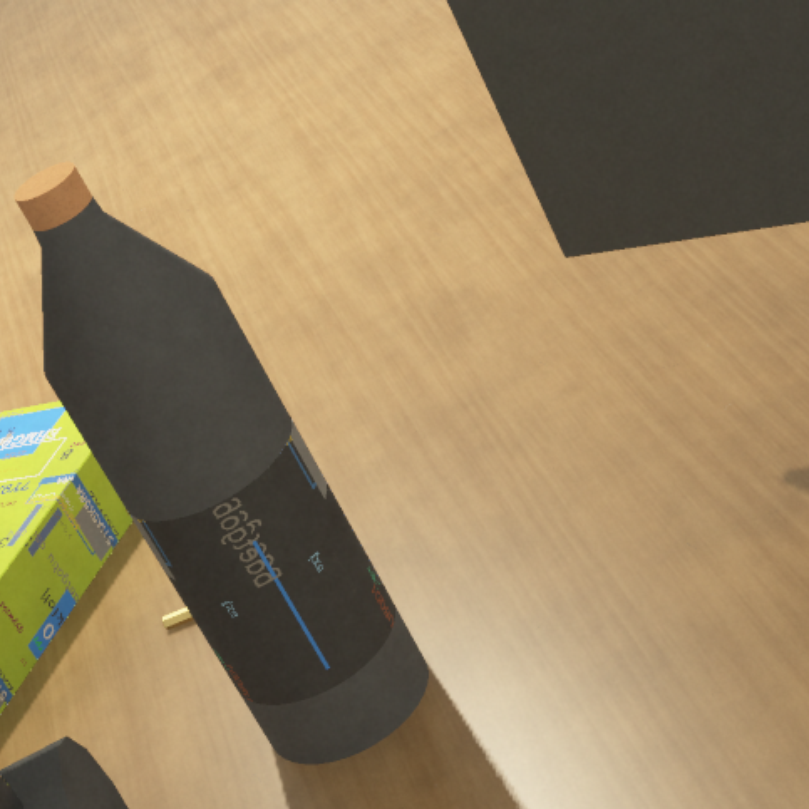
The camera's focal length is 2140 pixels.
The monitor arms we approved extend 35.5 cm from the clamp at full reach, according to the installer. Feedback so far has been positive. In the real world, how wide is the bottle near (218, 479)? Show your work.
Depth ≈ 97.8 cm
Edges: (126, 506), (286, 410)
Size in pixels = √((286 - 126)² + (506 - 410)²) = 187 px
Actual size = depth × size in pixels / focal length = 97.8 × 187 / 2140 = 8.5 cm
